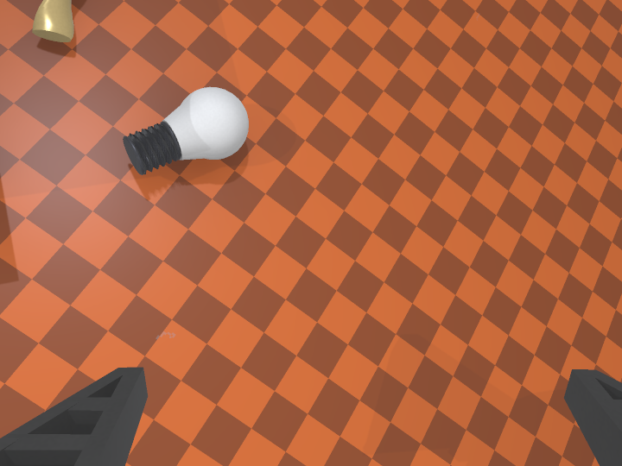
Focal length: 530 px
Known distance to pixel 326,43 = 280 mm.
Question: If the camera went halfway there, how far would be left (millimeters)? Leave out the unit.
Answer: 140

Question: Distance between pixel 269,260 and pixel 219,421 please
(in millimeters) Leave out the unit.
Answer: 71

